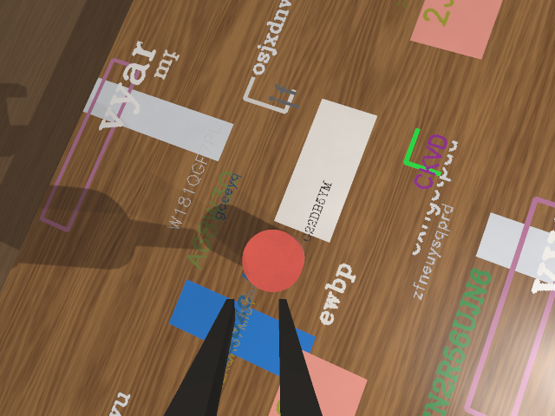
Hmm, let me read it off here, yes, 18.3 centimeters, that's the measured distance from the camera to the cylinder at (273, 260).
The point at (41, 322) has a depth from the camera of 24 centimeters.
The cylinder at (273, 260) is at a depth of 18.3 centimeters.
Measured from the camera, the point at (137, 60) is 25.9 centimeters away.
